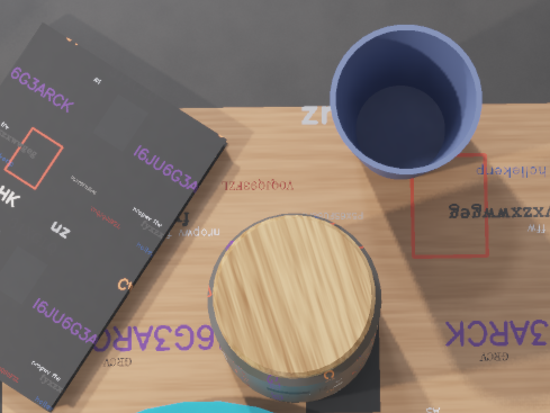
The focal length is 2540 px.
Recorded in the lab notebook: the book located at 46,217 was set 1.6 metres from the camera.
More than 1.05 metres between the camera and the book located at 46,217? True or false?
True.
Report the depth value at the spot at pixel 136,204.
About 1.6 metres.
